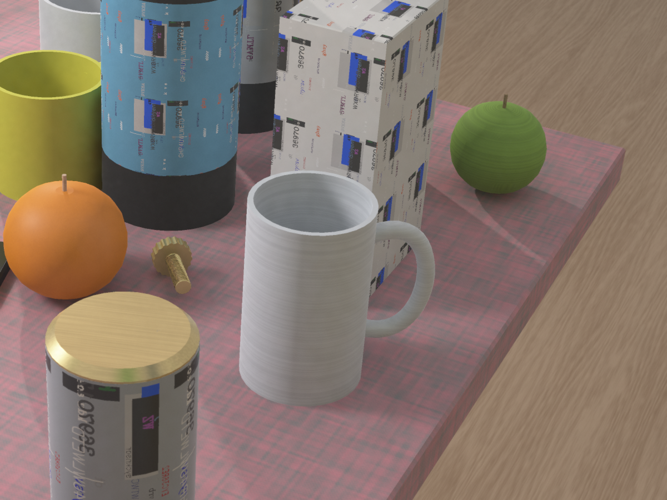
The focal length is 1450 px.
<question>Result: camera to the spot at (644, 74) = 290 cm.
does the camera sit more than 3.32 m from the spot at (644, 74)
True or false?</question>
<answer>false</answer>
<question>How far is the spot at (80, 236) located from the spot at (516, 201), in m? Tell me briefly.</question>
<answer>0.274 m</answer>
